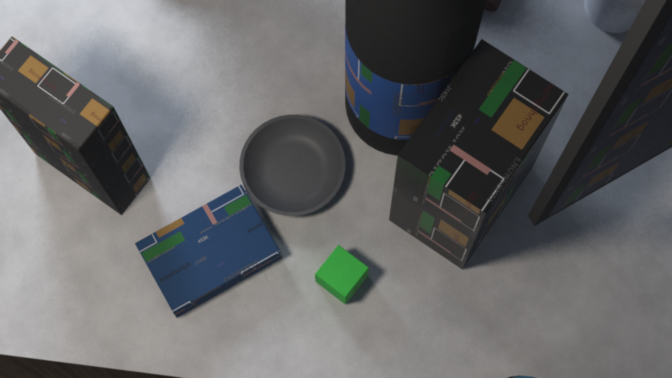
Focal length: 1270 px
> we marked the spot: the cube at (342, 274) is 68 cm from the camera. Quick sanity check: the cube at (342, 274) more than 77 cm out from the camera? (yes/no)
no
